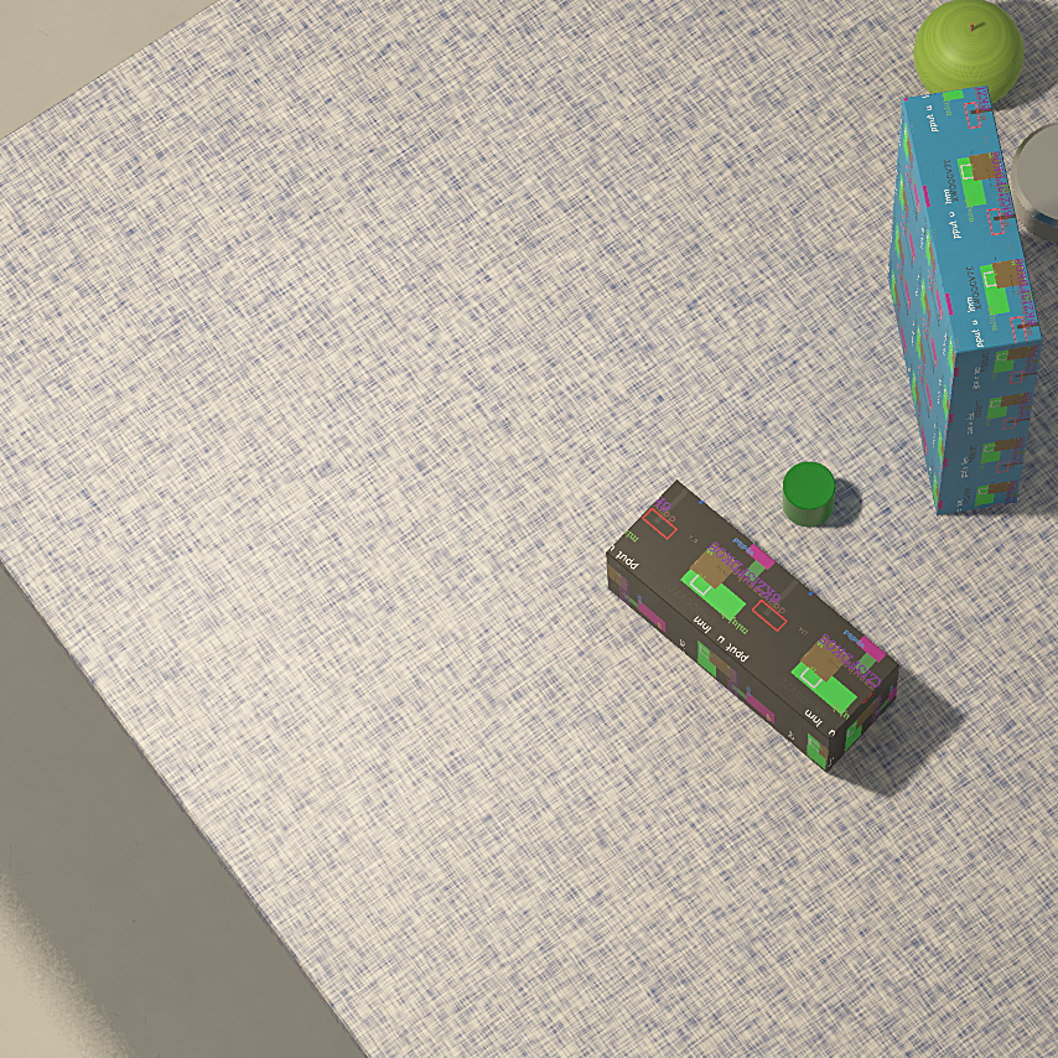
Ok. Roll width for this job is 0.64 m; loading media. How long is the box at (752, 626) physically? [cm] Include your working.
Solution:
Distance ~ 328.3 cm
Opposite edges: (633, 525), (870, 725)
Span in the image = sqrt((870 - 633)**2 + (725 - 525)**2) = 310 px
Focal length ~ 4850 px
True span = distance * span in the image / focal length = 328.3 * 310 / 4850 = 21.0 cm
